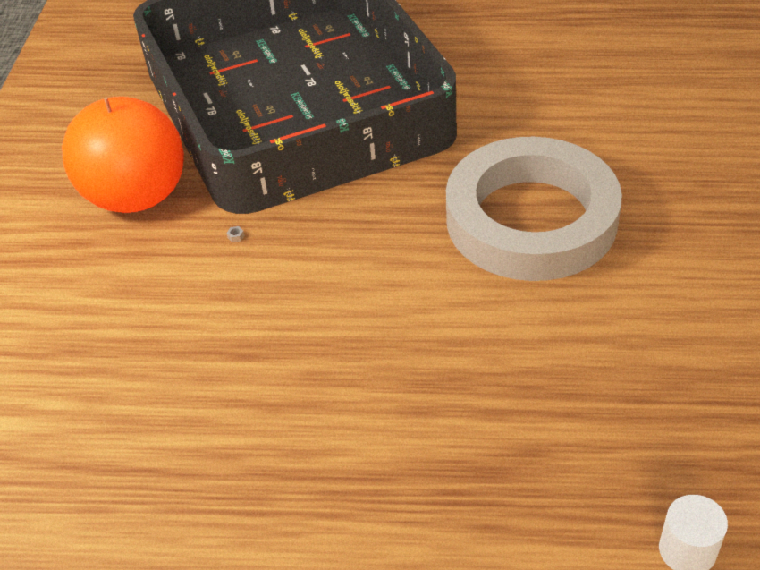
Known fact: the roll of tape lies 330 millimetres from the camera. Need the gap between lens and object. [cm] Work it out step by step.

Distance from the camera = 33.0 cm (given)
So the depth is 33.0 cm.
